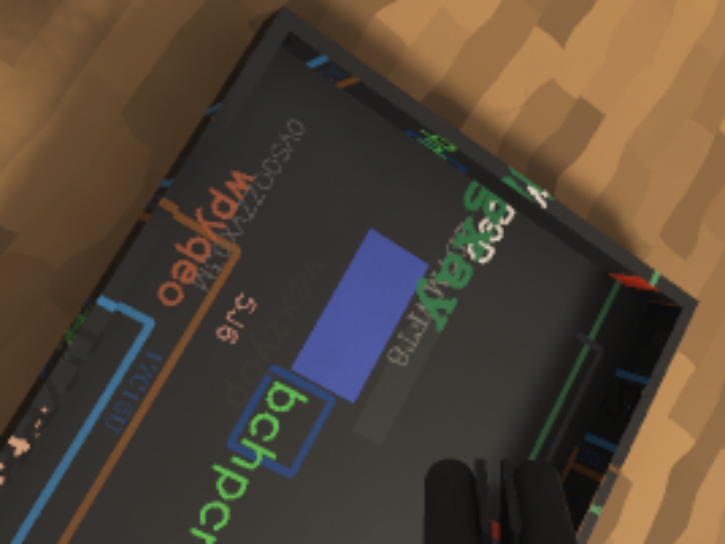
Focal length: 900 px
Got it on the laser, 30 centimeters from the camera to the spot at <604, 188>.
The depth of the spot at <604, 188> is 30 centimeters.
